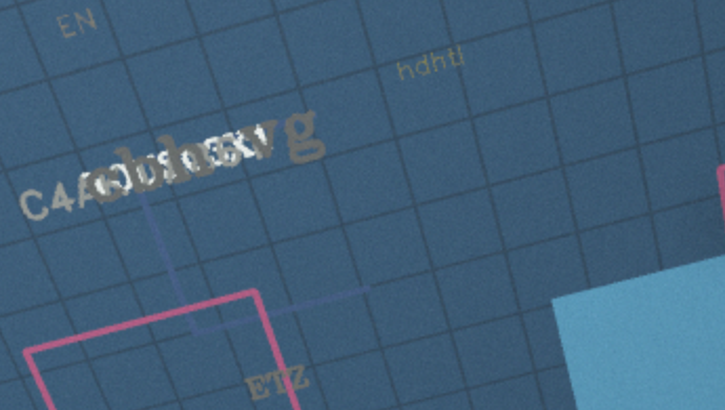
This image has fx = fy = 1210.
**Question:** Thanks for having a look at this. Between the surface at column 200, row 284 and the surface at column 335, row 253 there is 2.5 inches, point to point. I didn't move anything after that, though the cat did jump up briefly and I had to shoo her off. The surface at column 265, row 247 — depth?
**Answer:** about 21.5 inches

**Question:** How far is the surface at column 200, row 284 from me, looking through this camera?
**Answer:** about 21.8 inches

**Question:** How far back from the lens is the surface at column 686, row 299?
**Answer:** about 22.3 inches

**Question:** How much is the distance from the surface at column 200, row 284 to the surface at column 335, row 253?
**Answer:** 2.5 inches

